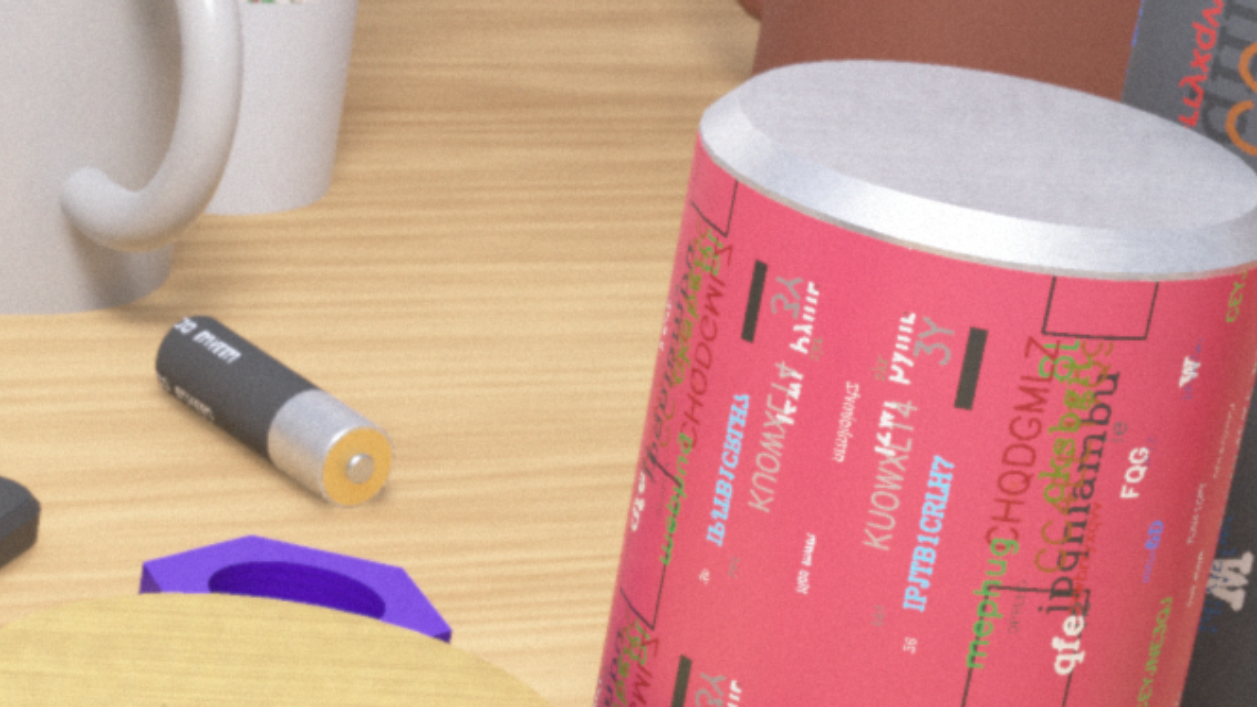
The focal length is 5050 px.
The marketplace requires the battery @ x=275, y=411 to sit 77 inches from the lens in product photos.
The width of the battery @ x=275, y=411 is 0.5 inches.
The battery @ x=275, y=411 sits 31.3 inches from the camera.
